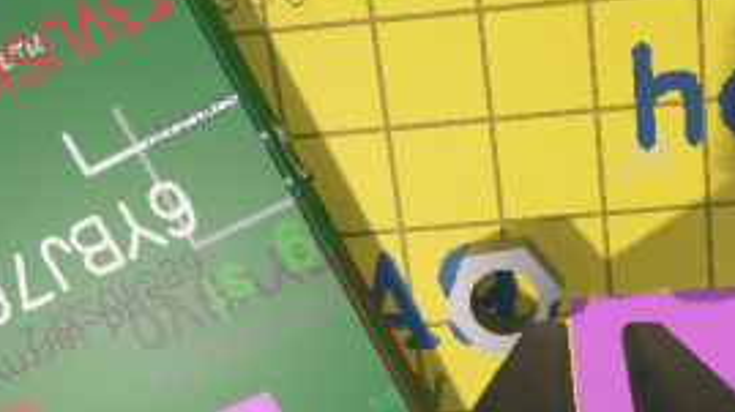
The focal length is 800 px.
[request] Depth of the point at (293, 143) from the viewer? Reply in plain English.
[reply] The point at (293, 143) is at a depth of 6.2 inches.
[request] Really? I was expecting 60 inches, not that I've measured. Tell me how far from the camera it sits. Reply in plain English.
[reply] The camera depth at the point at (293, 143) is 6.2 inches.
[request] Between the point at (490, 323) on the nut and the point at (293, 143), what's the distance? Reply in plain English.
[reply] The distance from the point at (490, 323) on the nut to the point at (293, 143) is 2 inches.
